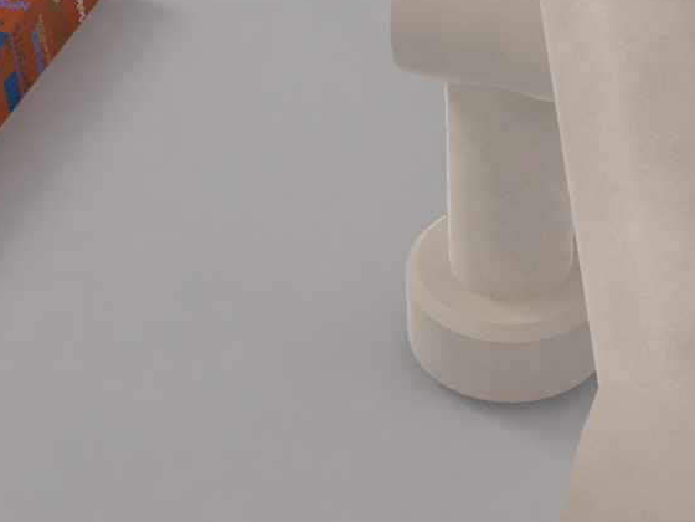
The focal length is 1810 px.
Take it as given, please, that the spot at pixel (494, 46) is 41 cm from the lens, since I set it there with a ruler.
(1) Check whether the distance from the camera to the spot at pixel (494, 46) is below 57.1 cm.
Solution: Yes
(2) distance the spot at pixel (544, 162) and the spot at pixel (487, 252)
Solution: About 3.2 cm
